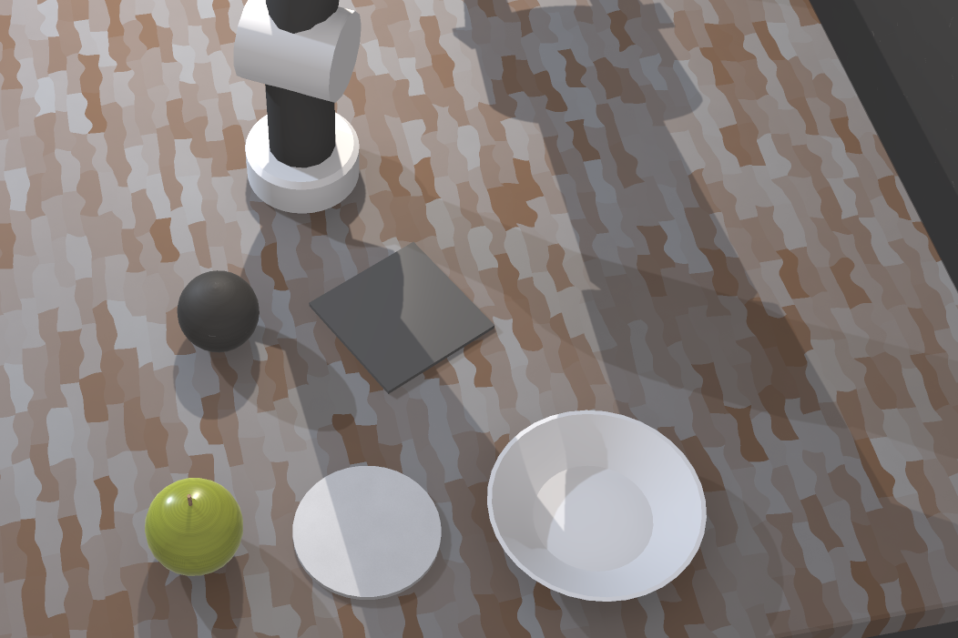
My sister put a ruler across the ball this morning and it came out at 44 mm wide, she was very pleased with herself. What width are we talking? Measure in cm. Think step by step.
Physical size = 4.4 cm (your figure)
So the width is 4.4 cm.
